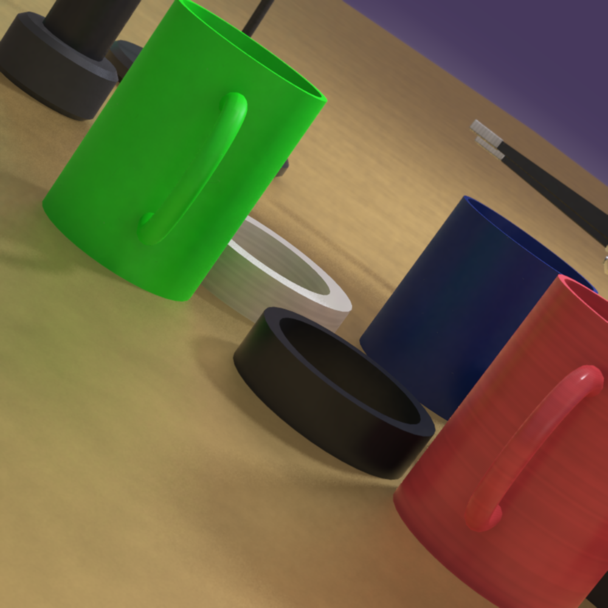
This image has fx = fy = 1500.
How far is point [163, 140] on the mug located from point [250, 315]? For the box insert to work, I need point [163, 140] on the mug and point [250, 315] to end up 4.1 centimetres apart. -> 12.1 centimetres.
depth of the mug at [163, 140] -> 63.9 centimetres.
